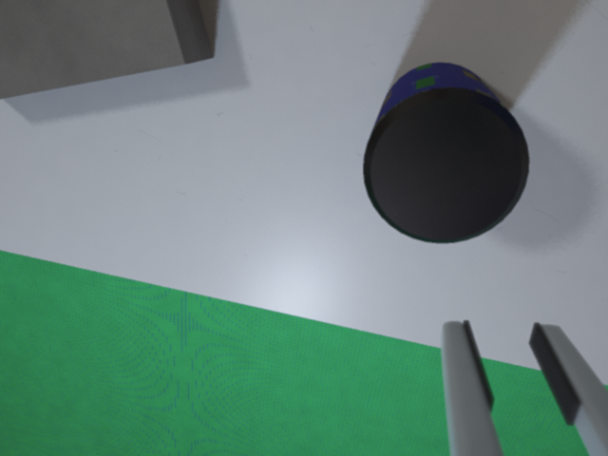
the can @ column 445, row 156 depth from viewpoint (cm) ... 19.8
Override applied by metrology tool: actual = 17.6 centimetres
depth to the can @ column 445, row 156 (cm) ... 17.6
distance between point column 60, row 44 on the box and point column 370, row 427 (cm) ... 114
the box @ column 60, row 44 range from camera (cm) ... 25.8
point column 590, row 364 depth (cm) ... 31
